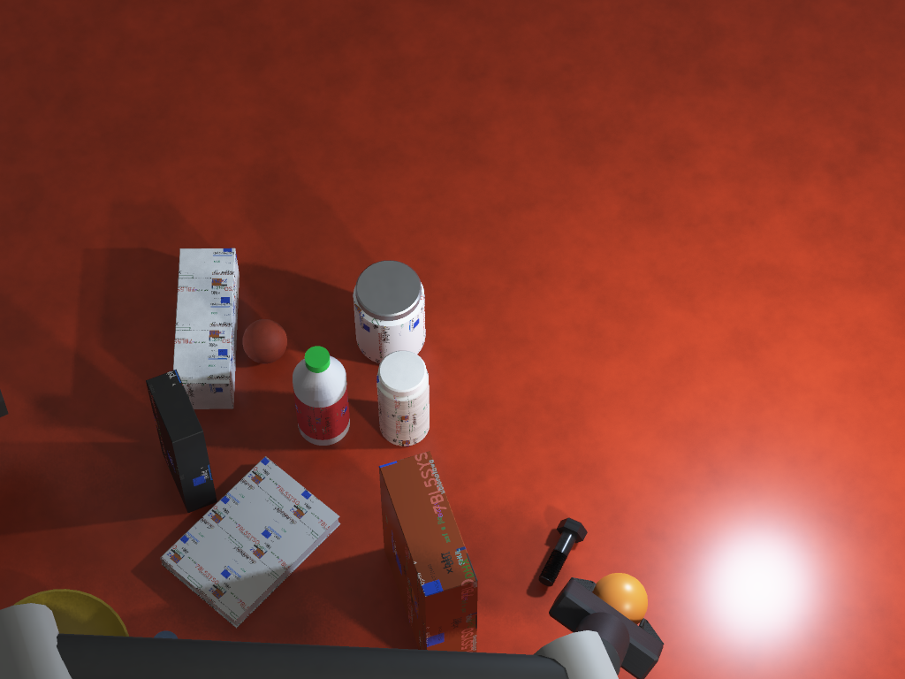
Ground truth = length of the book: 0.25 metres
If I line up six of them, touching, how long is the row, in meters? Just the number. 1.5
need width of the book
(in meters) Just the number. 0.17
